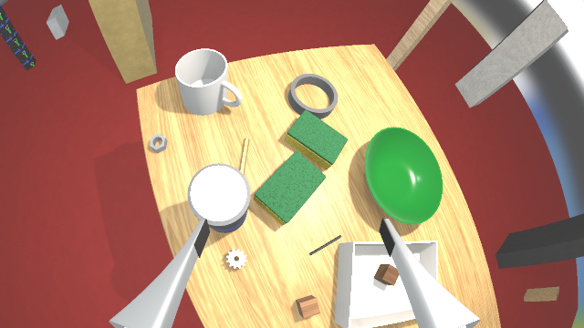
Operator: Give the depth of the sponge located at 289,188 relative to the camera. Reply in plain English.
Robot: Relative to the camera, the sponge located at 289,188 sits at a depth of 338 millimeters.
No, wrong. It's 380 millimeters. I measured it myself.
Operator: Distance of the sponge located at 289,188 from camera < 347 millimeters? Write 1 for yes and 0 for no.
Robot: 0
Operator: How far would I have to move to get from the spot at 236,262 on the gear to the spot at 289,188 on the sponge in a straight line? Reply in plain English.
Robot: The Euclidean distance from the spot at 236,262 on the gear to the spot at 289,188 on the sponge measures 146 millimeters.
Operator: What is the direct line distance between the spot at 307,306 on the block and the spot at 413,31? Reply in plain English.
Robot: As the crow flies, the spot at 307,306 on the block to the spot at 413,31 is 1844 millimeters.
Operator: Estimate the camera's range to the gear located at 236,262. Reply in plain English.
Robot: Seen from the camera, the gear located at 236,262 lies at a depth of 339 millimeters.
